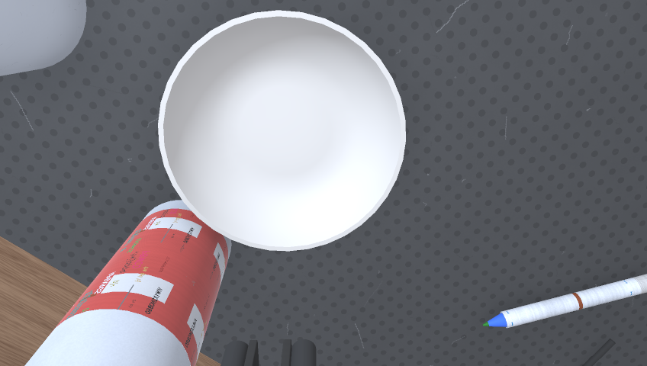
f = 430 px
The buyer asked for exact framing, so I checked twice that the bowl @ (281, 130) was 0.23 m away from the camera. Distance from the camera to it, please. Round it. That's given as 0.23 m.
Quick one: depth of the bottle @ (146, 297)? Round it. It's 0.16 m away.
